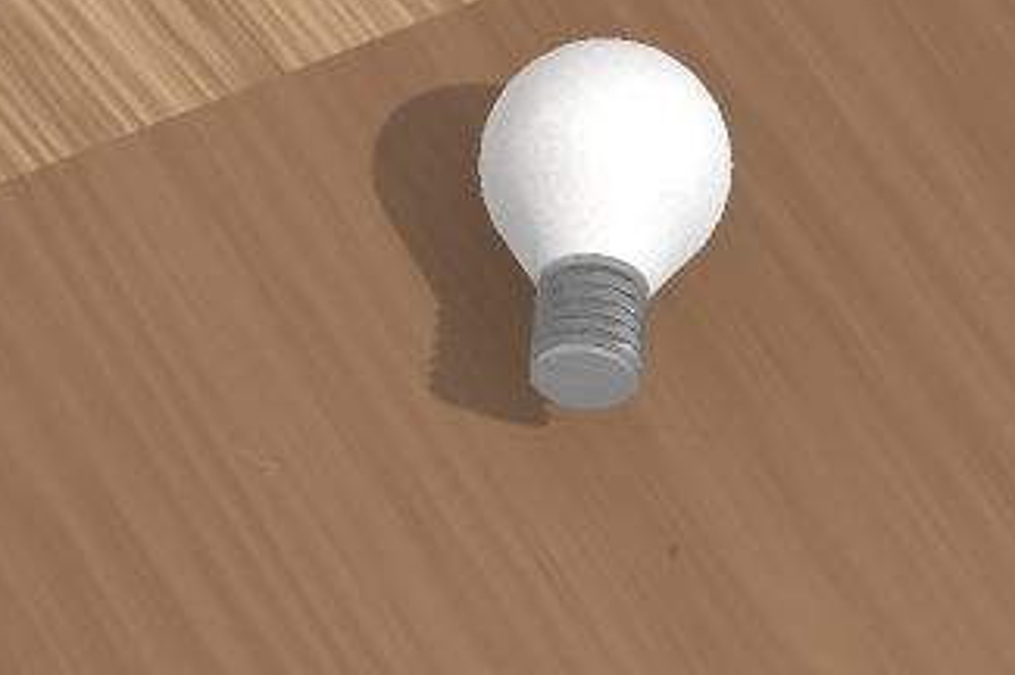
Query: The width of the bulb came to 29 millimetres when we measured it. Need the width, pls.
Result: 29 millimetres
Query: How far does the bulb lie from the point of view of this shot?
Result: 727 millimetres
